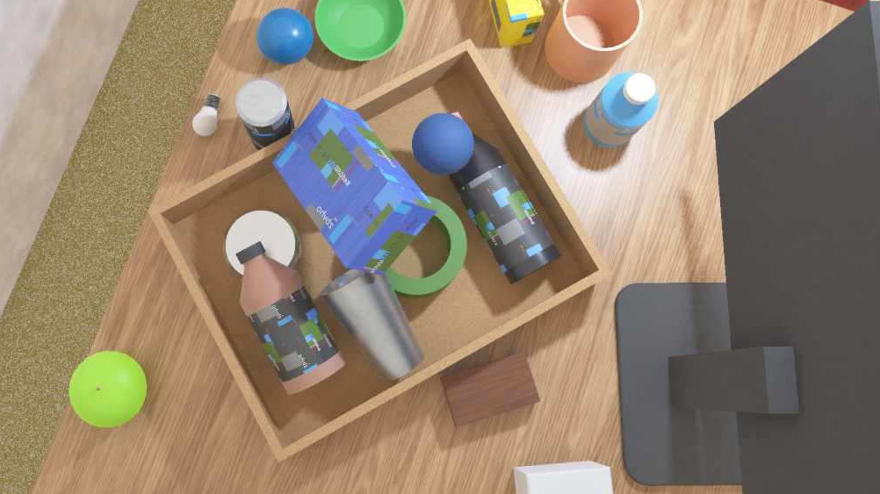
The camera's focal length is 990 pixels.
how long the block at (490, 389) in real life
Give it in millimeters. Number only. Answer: 96
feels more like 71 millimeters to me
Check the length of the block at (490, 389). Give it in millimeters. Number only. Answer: 96
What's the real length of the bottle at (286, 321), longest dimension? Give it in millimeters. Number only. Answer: 158
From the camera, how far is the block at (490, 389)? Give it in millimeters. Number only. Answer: 1068
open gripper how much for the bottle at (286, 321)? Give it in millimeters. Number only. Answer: 68
